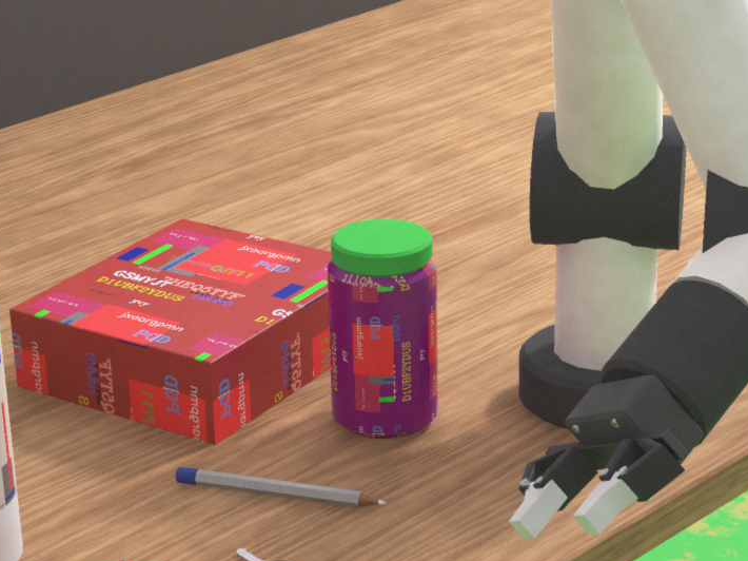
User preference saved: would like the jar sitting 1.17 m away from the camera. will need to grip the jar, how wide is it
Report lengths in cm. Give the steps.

Distance ≈ 128.6 cm
Edges: (329, 329), (436, 328)
Size in pixels = √((436 - 329)² + (329 - 328)²) = 107 px
Focal length ≈ 2070 px
Physical size = distance · size in pixels / focal length = 128.6 · 107 / 2070 = 6.6 cm
